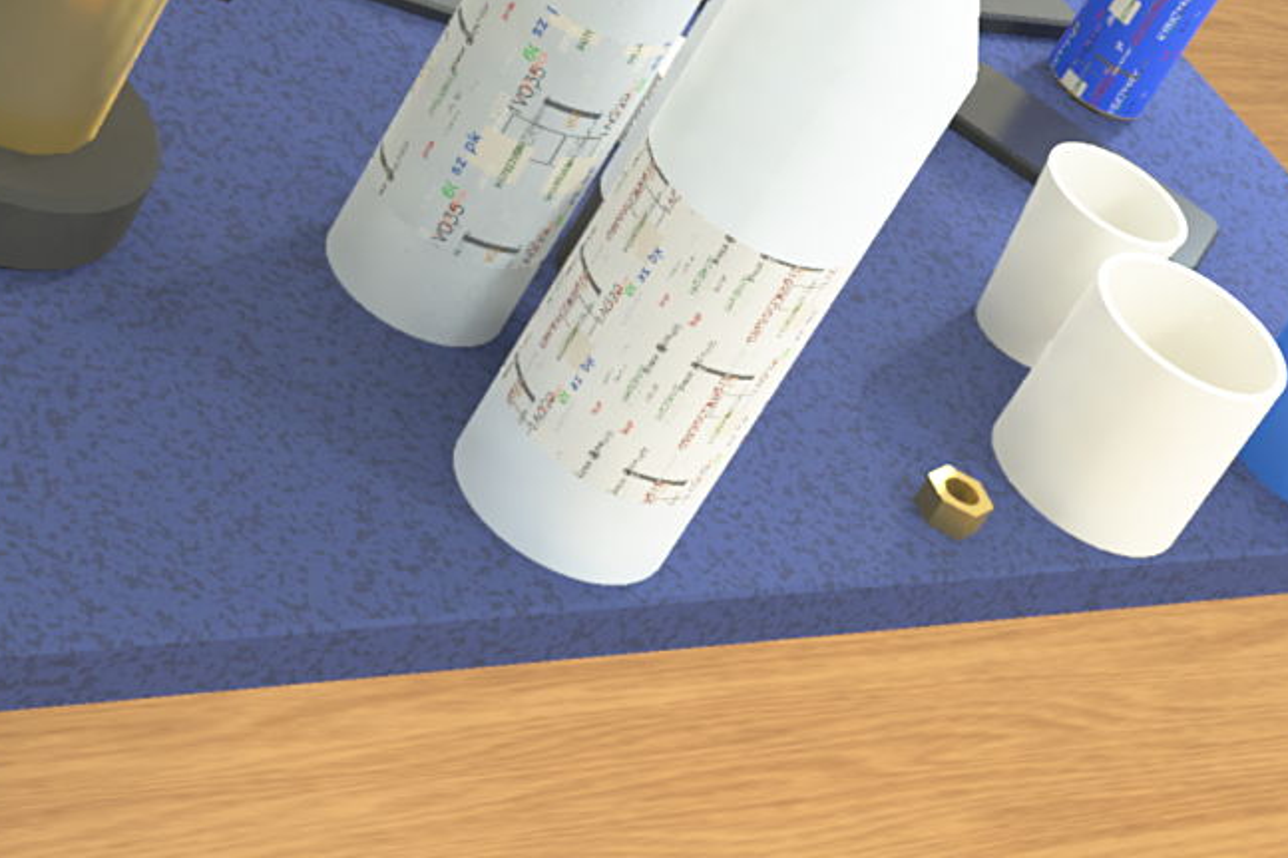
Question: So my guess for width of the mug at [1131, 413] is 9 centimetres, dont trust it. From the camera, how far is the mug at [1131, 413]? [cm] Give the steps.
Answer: Physical size ~ 8.7 cm
Opposite edges: (1050, 346), (1225, 466)
Apparent size = sqrt((1225 - 1050)**2 + (466 - 346)**2) = 212 px
Focal length ~ 4280 px
Depth = focal length * physical size / apparent size = 4280 * 8.7 / 212 = 175.6 cm
